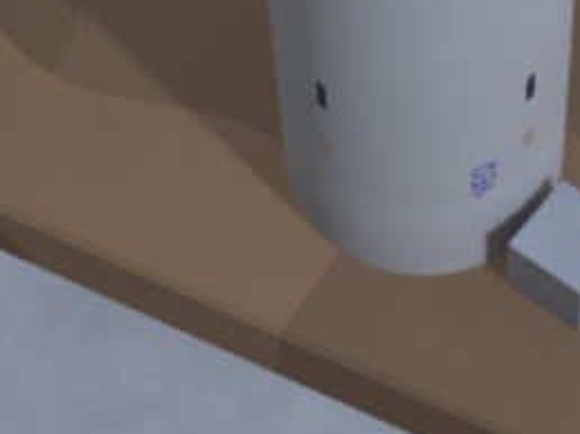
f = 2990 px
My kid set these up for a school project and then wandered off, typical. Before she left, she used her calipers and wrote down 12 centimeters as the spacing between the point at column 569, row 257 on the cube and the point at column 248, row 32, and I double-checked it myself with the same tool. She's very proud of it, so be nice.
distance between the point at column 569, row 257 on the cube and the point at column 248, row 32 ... 12 centimeters
